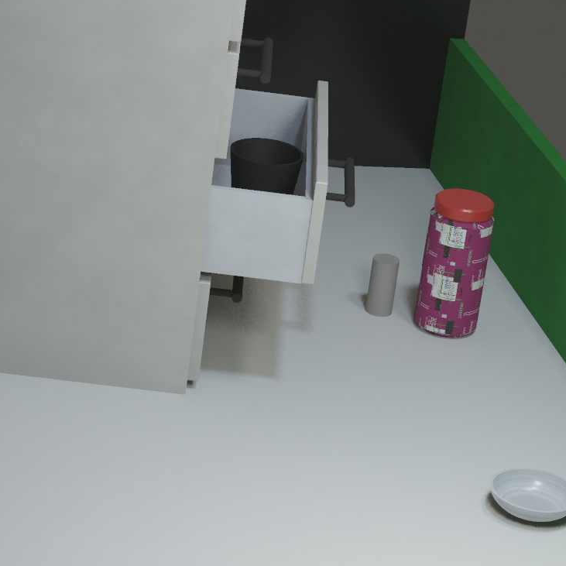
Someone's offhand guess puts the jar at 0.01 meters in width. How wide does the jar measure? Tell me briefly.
Width-wise, the jar comes in at 0.07 meters.
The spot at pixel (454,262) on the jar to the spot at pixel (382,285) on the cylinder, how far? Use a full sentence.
Taking depth into account, the spot at pixel (454,262) on the jar and the spot at pixel (382,285) on the cylinder are 0.1 meters apart.
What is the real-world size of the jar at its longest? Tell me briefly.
Along its longest axis, the jar measures 0.16 meters.
